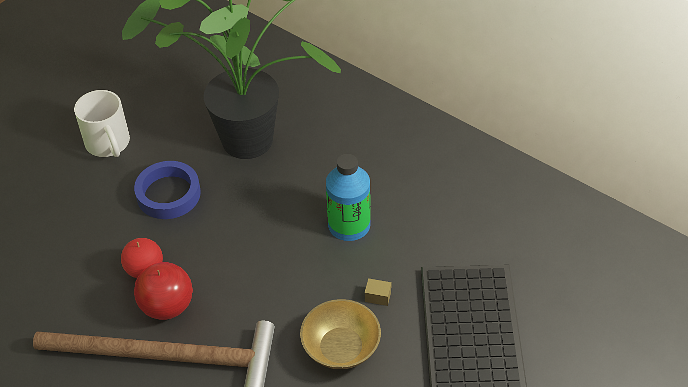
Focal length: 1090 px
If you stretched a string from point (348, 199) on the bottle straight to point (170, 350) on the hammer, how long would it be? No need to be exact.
Around 0.3 m
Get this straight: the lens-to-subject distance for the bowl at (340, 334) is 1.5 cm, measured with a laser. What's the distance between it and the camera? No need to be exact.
1.5 cm can't be right. It looks like about 1.5 m.
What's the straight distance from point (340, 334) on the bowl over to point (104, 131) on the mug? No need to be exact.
Around 0.5 m
